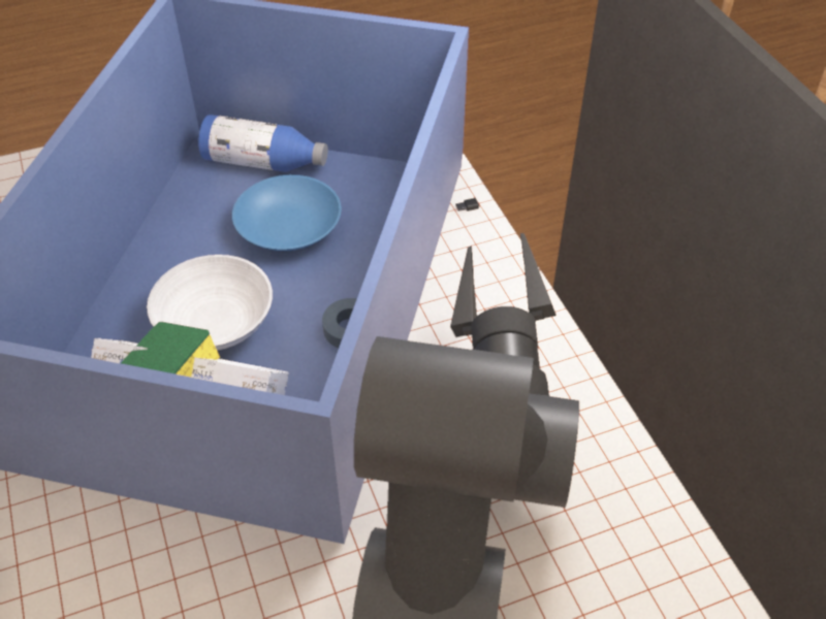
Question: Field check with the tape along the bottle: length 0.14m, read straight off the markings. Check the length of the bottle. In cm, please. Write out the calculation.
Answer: Actual span: about 14.0 cm (from the question)
Answer: 14.0 cm
